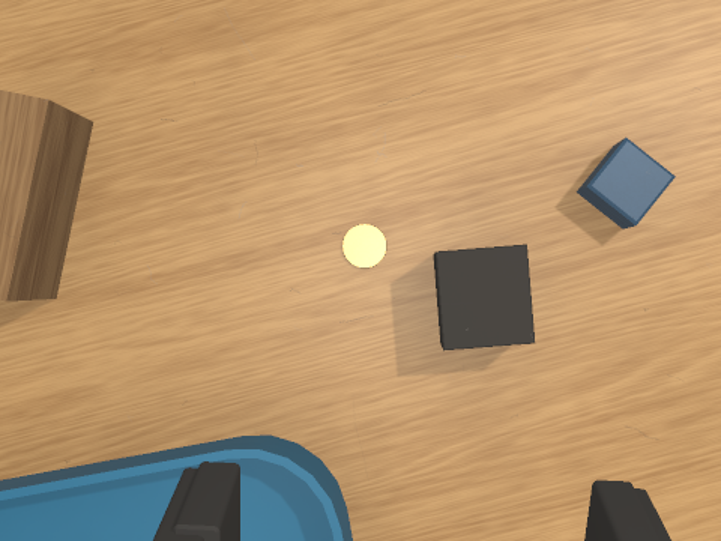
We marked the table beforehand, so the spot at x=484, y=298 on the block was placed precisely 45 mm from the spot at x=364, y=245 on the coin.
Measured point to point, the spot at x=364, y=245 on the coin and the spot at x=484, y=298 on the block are 45 mm apart.
